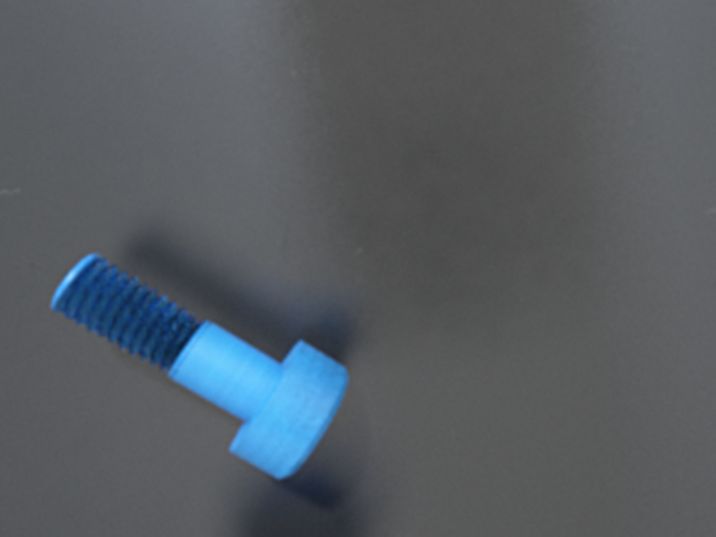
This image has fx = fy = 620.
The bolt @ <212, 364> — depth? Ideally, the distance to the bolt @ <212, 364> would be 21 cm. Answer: 18.2 cm
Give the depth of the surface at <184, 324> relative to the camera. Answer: 18.6 cm
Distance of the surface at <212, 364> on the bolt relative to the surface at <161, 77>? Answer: 8.2 cm
